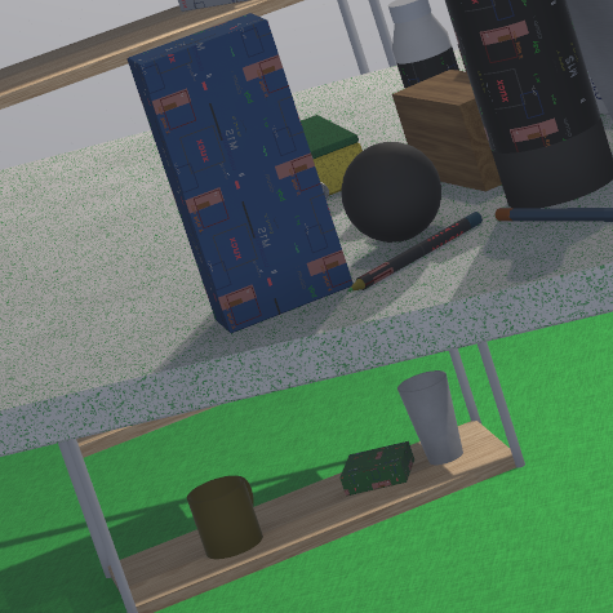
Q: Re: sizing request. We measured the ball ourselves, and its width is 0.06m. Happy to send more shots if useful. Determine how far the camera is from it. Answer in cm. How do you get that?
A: Real span ~ 6.0 cm, as given
Edge pixels: (341, 192), (440, 192)
Span in pixels = 440 - 341 = 99 px
Focal length ~ 2820 px
Distance from the camera = focal length * real span / span in pixels = 2820 * 6.0 / 99 = 170.9 cm
